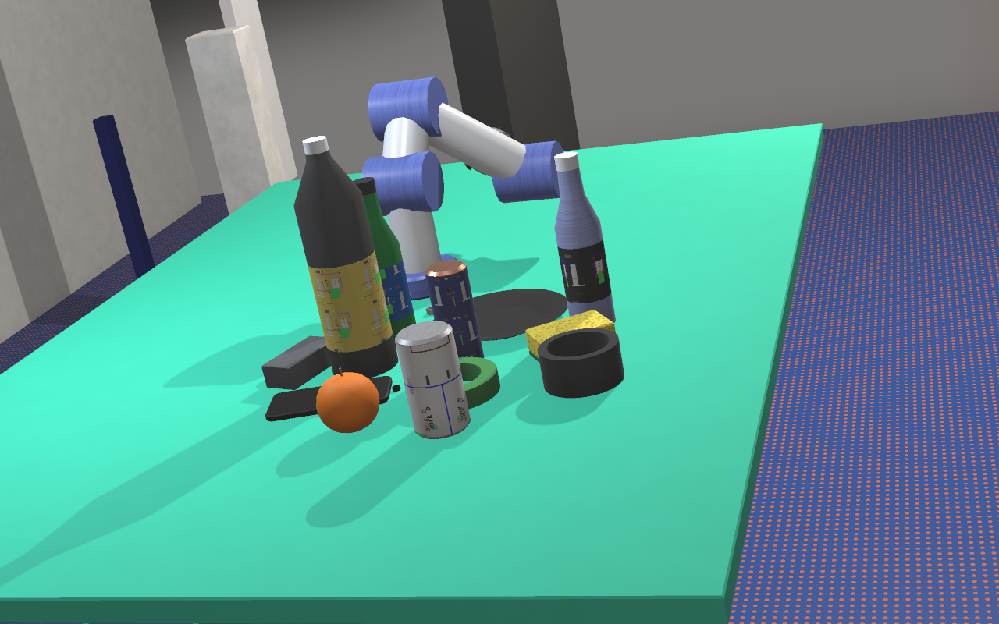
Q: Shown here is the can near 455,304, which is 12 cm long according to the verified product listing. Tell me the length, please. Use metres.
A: 0.12 m
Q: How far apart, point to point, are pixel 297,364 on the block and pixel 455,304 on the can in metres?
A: roughly 0.23 m
